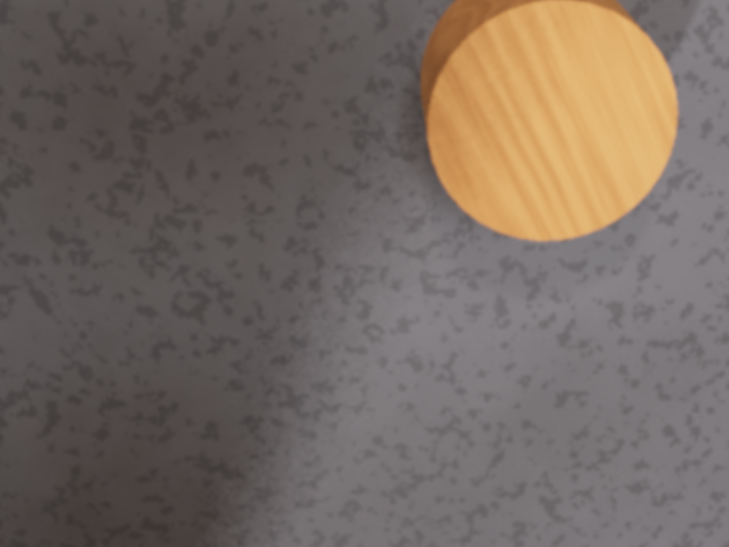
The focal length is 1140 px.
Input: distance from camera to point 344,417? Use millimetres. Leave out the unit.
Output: 257
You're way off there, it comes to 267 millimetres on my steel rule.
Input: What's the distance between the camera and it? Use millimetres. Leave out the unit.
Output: 267
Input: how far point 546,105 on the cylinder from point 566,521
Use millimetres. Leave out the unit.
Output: 122
